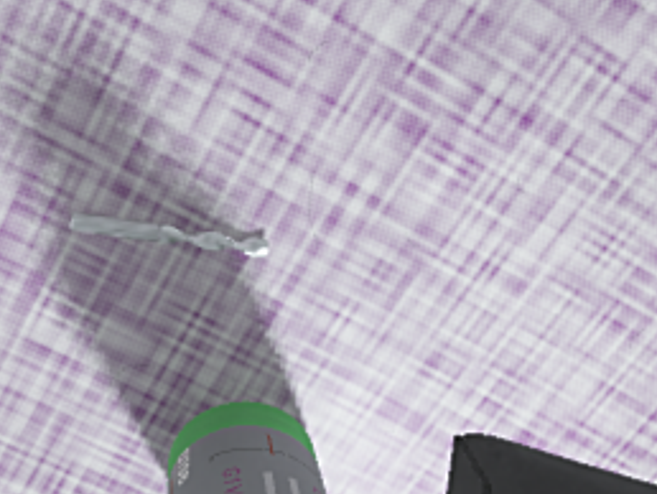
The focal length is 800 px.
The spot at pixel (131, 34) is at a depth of 0.221 metres.
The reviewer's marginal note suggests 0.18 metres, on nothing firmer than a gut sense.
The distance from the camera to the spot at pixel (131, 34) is 0.221 metres.
